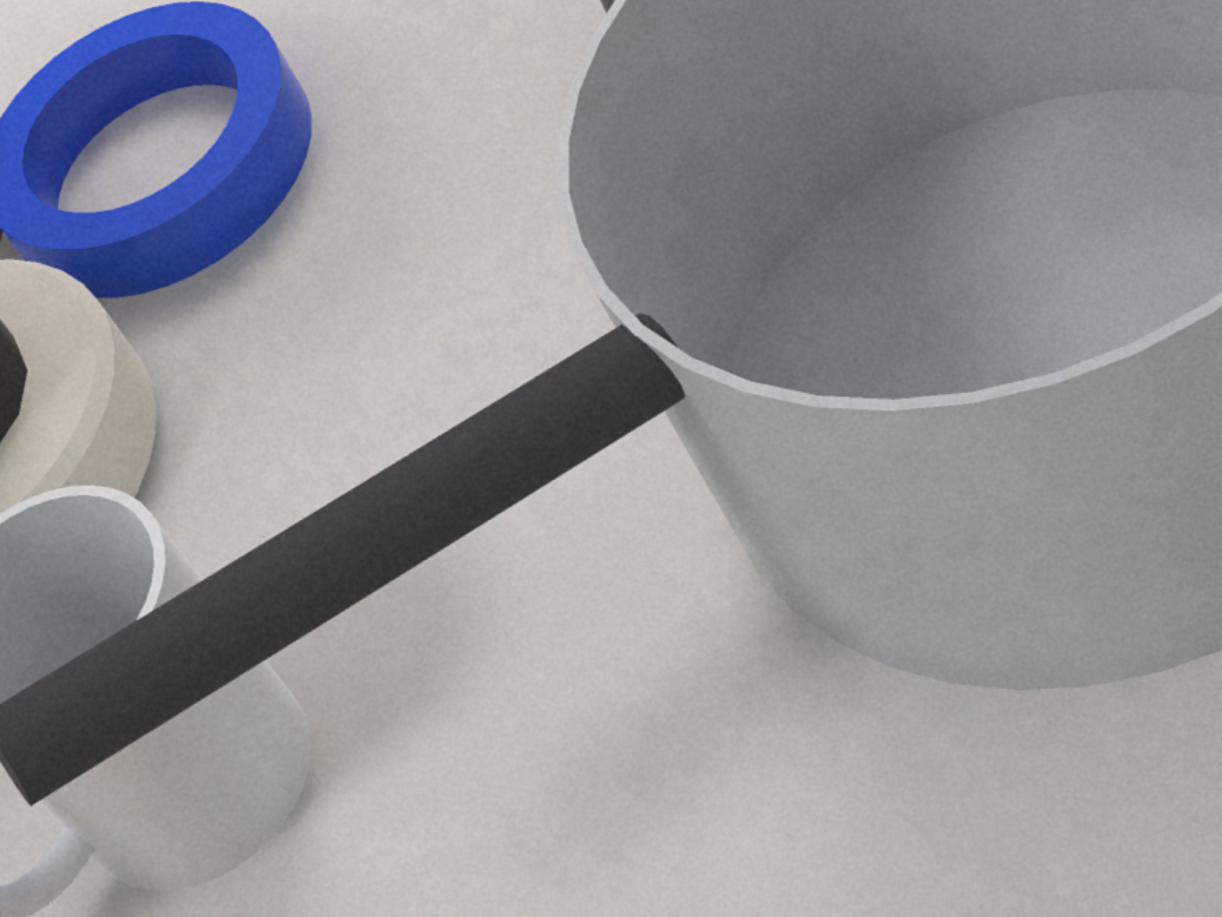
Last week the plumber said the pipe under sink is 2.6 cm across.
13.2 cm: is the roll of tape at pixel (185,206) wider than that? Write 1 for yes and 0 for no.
0
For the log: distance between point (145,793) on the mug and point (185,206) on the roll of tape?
It comes to 22.5 cm.
